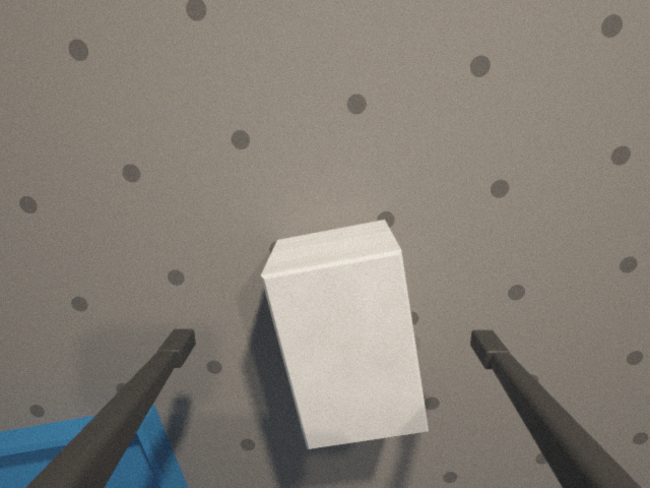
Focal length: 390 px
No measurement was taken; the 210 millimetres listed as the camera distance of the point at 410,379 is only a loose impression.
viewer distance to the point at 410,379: 151 millimetres
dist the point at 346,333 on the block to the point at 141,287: 112 millimetres
